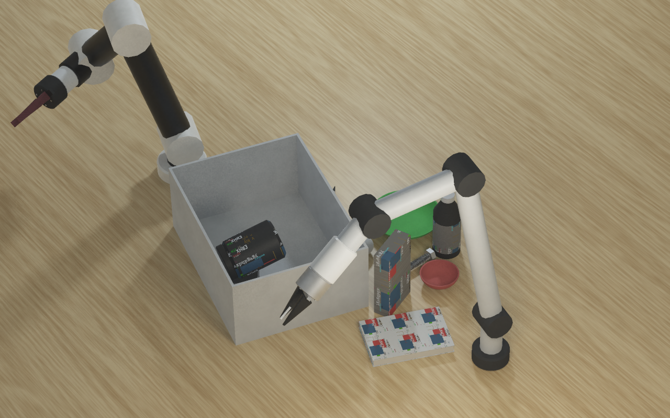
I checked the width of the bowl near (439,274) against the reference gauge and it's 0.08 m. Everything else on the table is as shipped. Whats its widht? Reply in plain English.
0.08 m wide.
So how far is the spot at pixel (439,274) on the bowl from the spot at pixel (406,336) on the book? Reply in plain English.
0.21 m
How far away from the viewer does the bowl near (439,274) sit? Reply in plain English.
That's 4.7 m.
